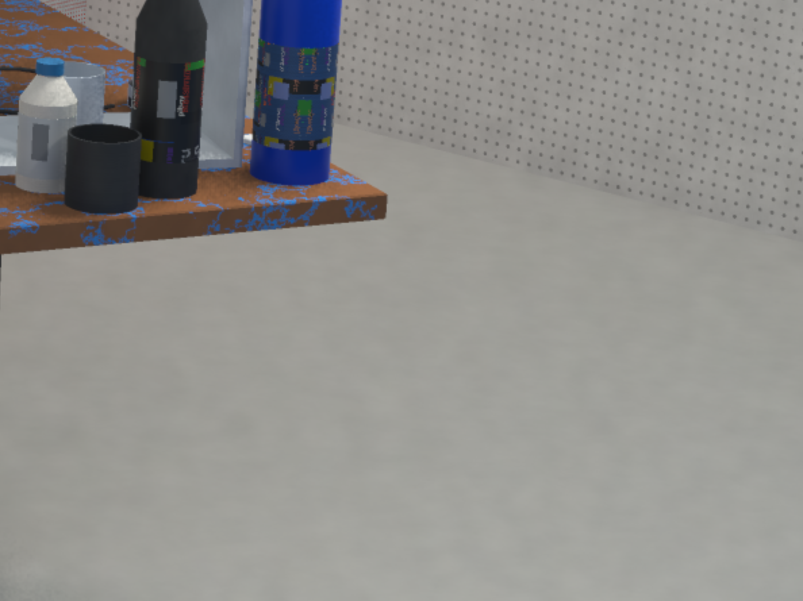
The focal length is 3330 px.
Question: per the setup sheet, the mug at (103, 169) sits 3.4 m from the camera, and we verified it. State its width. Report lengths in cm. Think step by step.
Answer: Depth = 340.0 cm, as given
Opposite edges: (67, 167), (138, 171)
Apparent size = √((138 − 67)² + (171 − 167)²) = 71 px
True size = depth × apparent size ÷ focal length = 340.0 × 71 ÷ 3330 = 7.2 cm
